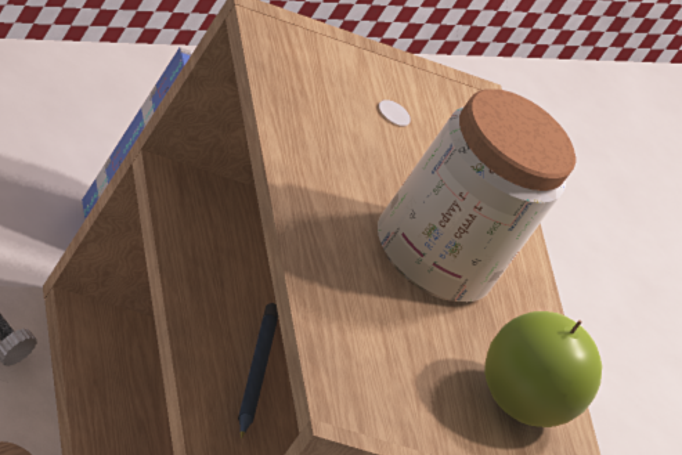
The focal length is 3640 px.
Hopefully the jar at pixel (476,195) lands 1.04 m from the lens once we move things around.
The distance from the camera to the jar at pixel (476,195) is 2.25 m.
